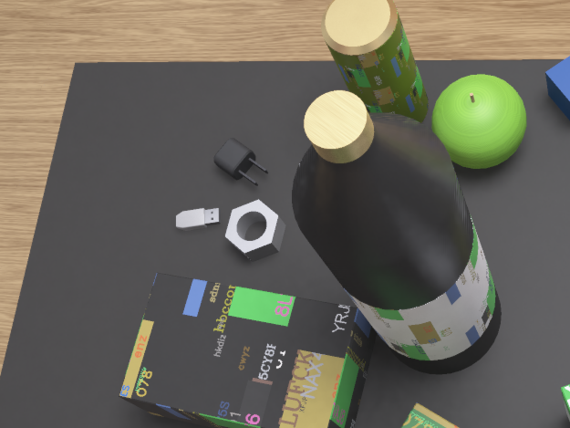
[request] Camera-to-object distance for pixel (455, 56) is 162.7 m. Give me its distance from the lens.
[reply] That 162.7 m doesn't fit this picture. I'd estimate 162.7 cm.
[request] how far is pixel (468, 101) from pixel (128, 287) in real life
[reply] 30.5 cm
